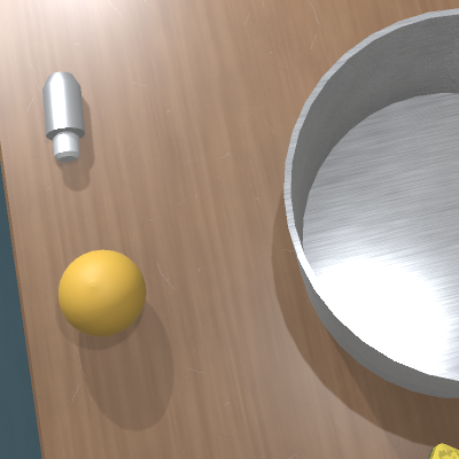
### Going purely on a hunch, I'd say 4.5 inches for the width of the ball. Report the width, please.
1.6 inches.

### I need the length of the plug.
1.9 inches.

